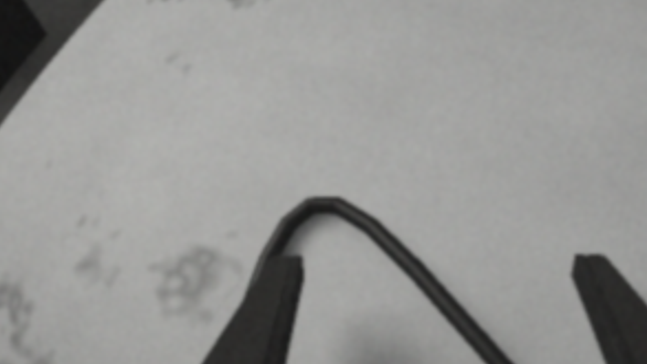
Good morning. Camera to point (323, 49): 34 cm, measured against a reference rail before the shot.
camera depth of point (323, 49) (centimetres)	34
